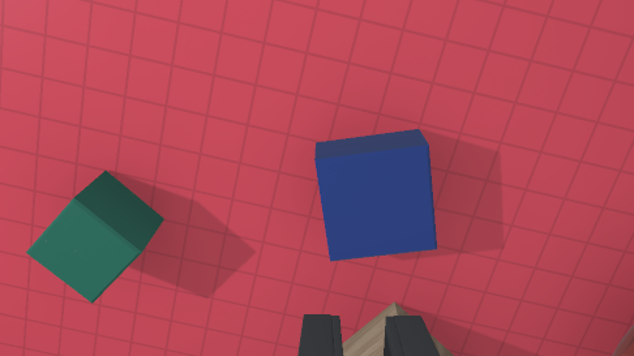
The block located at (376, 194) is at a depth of 158 millimetres.
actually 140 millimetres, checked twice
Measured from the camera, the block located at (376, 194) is 140 millimetres away.
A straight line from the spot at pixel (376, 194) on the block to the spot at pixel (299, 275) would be 44 millimetres long.
